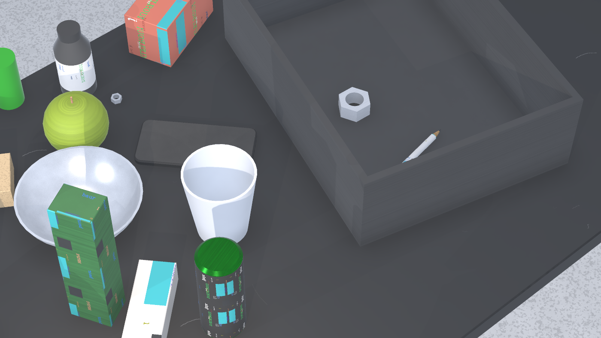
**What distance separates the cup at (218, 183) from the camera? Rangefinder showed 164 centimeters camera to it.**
164 centimeters

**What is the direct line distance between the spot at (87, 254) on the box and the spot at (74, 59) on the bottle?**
37 centimeters

